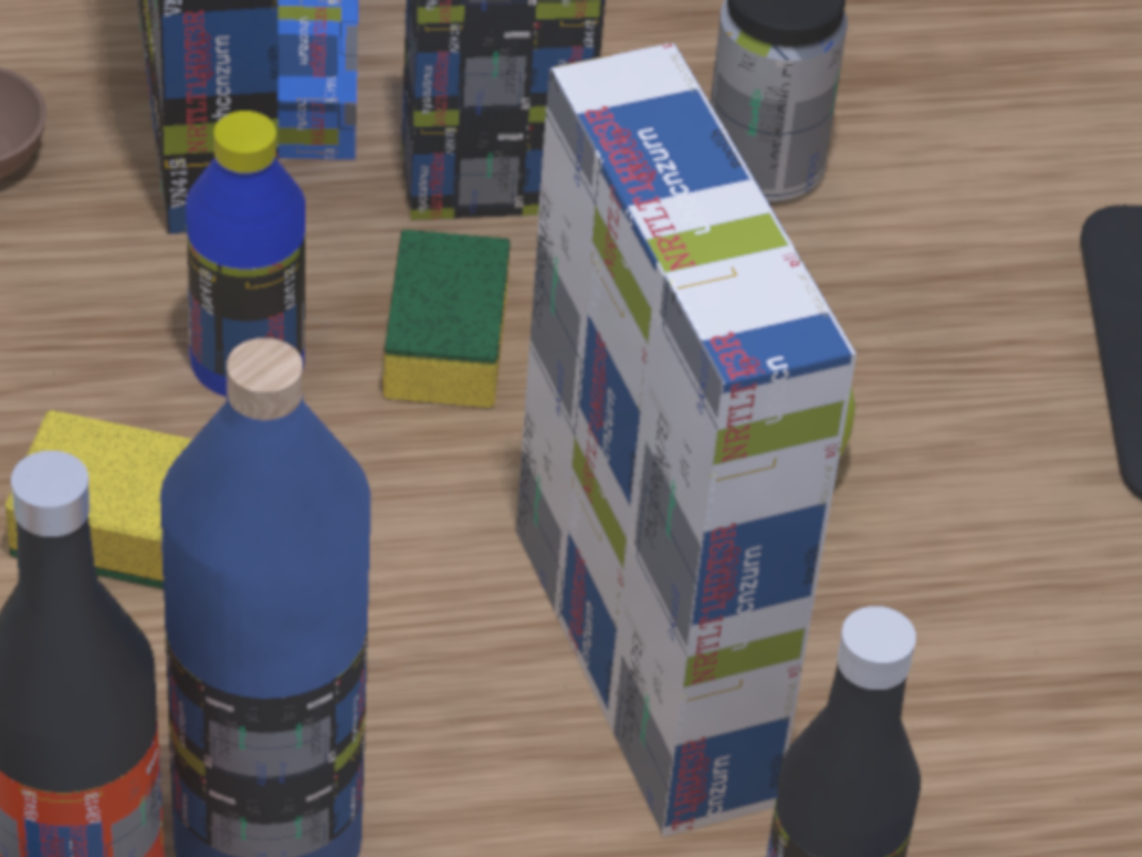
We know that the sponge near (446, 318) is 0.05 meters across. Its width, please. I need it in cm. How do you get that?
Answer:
Physical span ≈ 5.0 cm, as given
There's nothing to calculate: the width is 5.0 cm.
